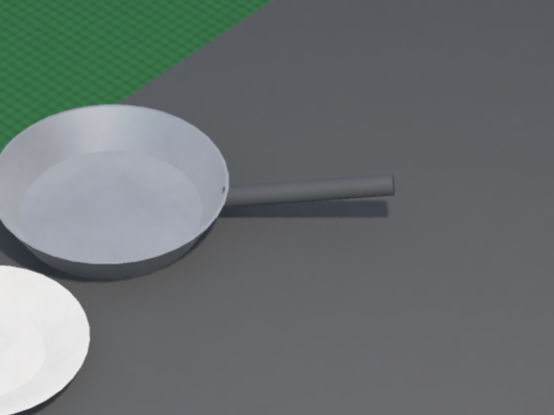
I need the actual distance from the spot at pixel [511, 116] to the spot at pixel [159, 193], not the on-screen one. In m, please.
It comes to 0.4 m.

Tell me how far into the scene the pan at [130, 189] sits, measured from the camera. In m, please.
The camera is 2.1 m from the pan at [130, 189].

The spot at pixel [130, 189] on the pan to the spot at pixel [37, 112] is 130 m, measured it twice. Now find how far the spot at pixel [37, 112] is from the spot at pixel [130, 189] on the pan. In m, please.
Roughly 1.46 m. The 130 m figure must have the wrong number or unit.

